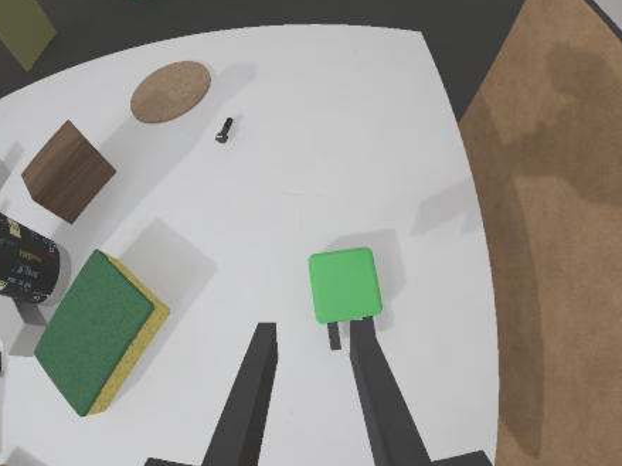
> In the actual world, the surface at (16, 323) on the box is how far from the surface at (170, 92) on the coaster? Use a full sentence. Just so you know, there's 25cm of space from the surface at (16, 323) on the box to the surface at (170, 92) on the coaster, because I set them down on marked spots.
The Euclidean distance from the surface at (16, 323) on the box to the surface at (170, 92) on the coaster measures 25cm.
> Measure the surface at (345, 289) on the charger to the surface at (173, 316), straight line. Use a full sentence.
Between the surface at (345, 289) on the charger and the surface at (173, 316), the distance is 11.7cm.
